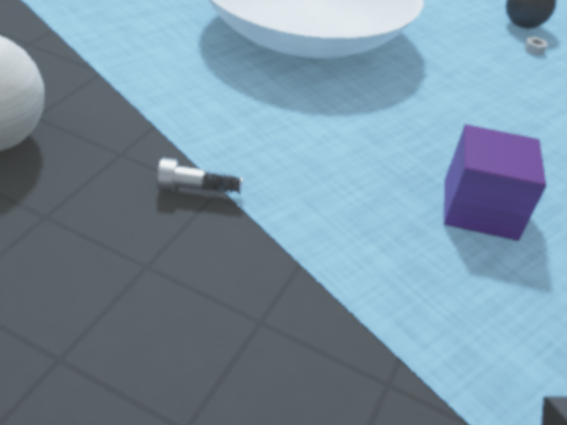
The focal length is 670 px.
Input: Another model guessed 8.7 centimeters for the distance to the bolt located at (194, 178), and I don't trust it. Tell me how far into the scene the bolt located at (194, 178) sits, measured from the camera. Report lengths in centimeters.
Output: Its depth is about 31.2 centimeters.
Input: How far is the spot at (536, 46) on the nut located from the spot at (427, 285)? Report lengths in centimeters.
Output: My estimate is 24.7 centimeters.
